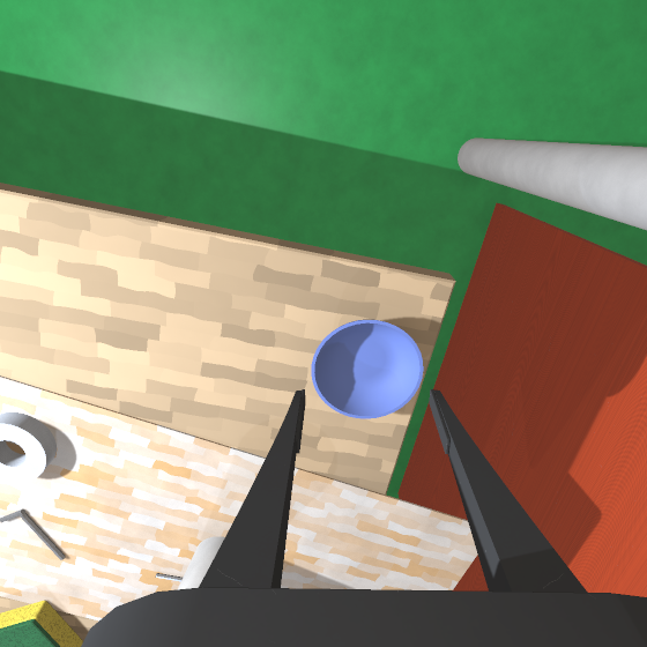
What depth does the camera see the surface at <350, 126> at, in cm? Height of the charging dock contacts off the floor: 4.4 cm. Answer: ~118.2 cm
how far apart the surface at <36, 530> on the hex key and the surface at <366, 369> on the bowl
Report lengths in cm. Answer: ~41.3 cm
